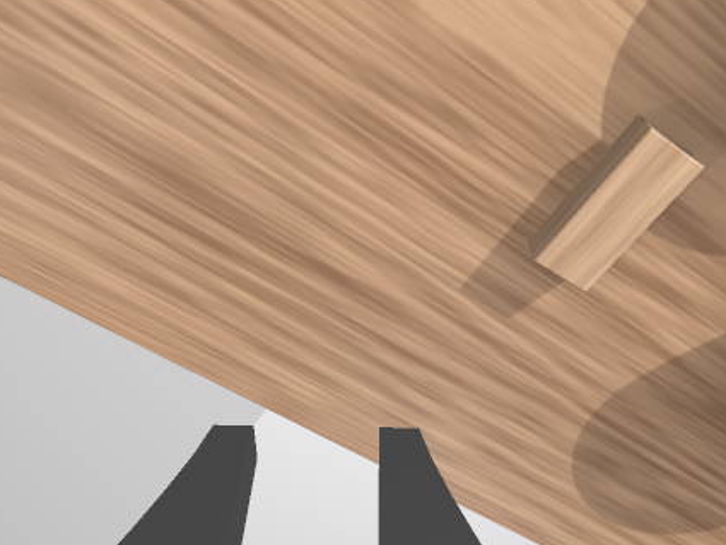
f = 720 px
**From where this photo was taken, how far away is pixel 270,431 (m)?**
Roughly 1.528 m.

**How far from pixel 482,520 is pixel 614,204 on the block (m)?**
Roughly 1.503 m.

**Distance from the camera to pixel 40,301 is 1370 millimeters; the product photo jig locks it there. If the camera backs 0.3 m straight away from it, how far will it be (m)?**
1.67 m.

